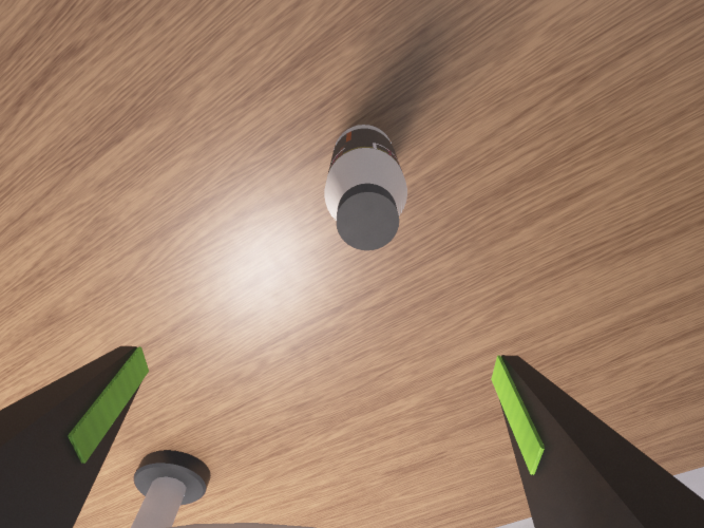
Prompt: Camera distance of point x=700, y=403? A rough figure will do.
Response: 0.42 m

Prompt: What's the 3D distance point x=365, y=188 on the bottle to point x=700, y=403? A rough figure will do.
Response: 0.5 m

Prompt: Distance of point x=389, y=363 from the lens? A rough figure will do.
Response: 0.39 m

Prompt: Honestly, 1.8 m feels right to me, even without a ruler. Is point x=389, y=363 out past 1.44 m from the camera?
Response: nope

